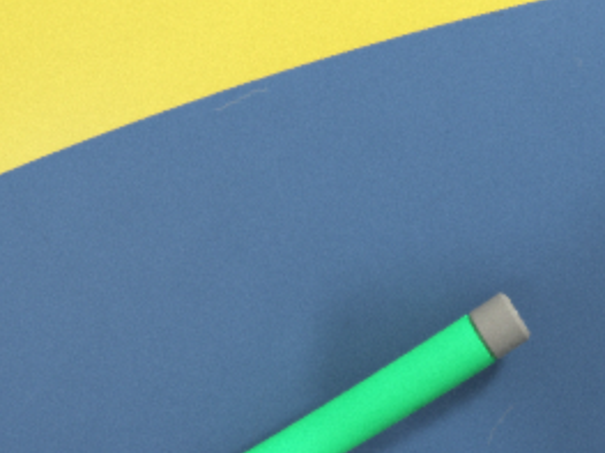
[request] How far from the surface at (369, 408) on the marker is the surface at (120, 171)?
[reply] around 7.8cm
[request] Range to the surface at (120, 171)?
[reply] around 15.2cm
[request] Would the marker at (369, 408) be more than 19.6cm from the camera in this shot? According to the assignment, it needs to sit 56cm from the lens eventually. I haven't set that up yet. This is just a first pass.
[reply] no
